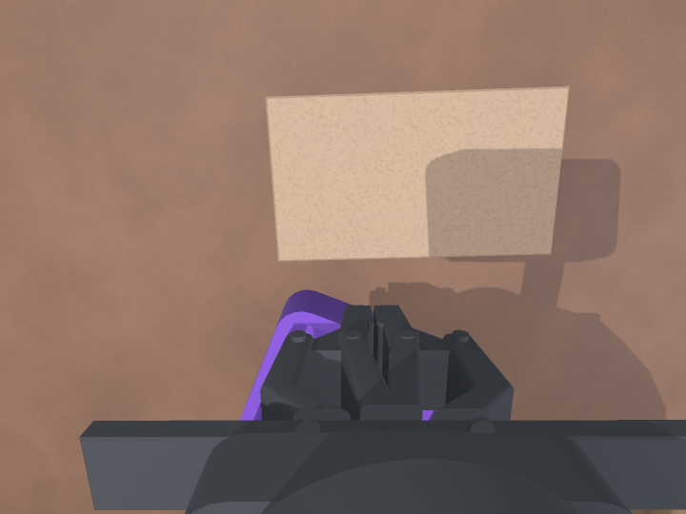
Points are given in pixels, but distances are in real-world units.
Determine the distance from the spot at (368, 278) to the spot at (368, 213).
5.2 centimetres
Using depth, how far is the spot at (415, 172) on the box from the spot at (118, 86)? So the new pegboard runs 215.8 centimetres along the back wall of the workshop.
13.5 centimetres
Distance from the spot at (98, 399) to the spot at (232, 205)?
13.4 centimetres
